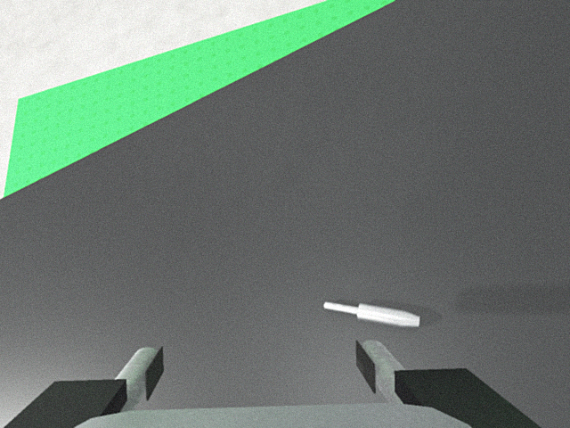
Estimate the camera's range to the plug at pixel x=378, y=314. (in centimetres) 22.5
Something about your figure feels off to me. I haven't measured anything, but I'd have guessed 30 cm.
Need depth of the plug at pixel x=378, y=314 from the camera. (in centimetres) 22.5
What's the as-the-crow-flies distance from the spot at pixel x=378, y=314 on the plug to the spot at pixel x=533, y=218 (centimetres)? 9
